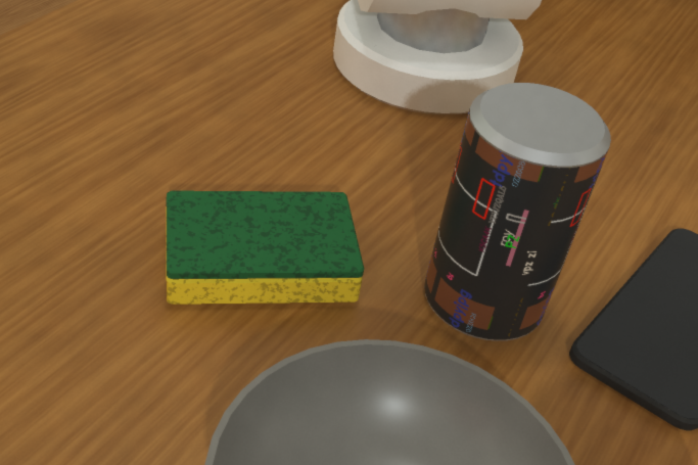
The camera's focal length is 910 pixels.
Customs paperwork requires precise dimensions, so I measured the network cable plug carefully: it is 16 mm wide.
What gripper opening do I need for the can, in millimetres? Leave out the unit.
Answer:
64
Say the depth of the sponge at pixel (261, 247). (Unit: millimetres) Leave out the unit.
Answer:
479
